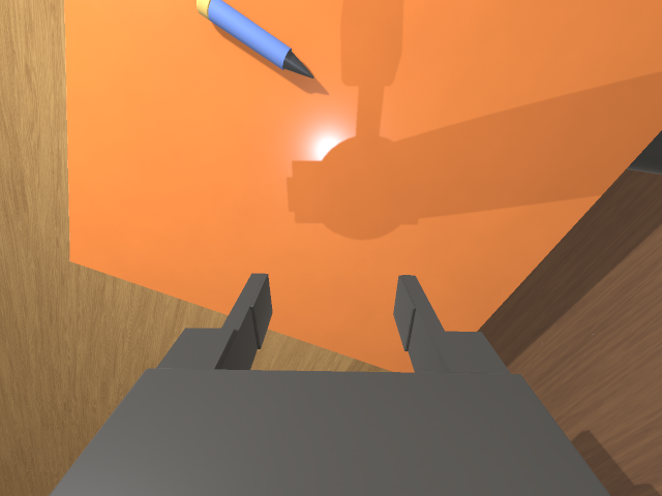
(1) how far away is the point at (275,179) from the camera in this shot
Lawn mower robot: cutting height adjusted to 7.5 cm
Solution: 26.2 cm
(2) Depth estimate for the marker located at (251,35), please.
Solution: 19.9 cm
